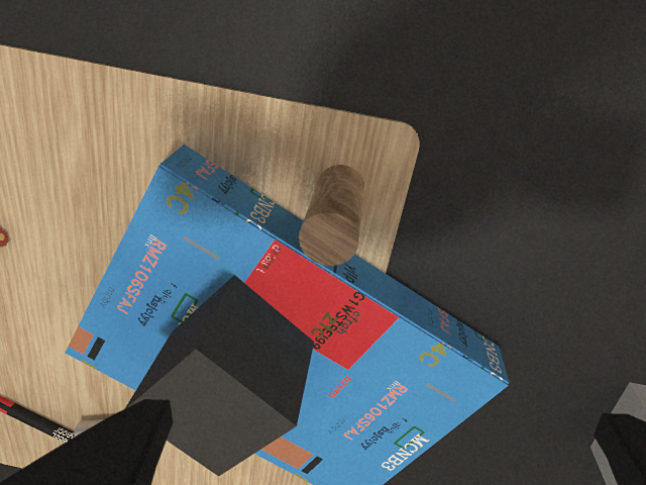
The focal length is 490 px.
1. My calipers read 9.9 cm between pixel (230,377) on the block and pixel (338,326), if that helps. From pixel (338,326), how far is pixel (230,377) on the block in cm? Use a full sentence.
A straight line from pixel (230,377) on the block to pixel (338,326) would be 9.9 cm long.
